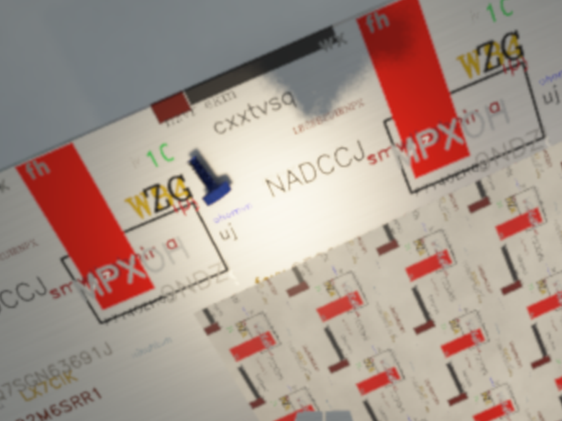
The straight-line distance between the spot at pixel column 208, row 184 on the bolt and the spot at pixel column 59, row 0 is 92.3 cm.
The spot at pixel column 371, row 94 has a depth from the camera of 32.5 cm.
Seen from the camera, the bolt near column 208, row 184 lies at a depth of 33 cm.
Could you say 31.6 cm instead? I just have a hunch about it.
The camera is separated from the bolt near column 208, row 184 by 33 cm.
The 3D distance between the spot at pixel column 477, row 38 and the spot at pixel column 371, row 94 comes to 7.4 cm.
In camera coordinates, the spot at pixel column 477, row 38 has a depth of 31.5 cm.
